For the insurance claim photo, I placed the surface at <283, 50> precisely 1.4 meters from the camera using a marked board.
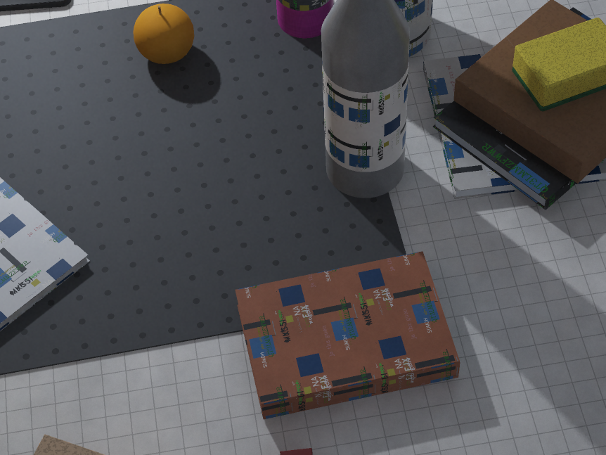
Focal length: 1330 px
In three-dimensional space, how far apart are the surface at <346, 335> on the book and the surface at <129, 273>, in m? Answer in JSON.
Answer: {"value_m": 0.221}
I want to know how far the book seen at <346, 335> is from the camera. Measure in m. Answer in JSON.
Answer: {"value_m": 1.161}
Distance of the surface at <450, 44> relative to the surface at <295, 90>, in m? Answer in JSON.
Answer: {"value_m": 0.175}
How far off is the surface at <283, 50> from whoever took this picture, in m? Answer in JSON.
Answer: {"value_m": 1.4}
